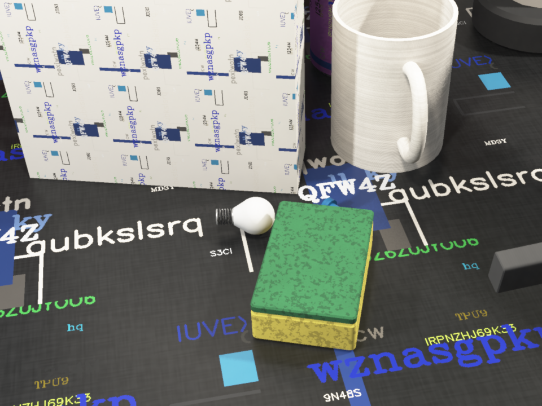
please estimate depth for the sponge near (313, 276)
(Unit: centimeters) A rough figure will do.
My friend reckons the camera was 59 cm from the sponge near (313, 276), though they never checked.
53 cm.

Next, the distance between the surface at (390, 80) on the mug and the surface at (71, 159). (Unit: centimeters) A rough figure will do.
24 cm.

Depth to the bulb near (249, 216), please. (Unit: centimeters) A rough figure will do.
59 cm.

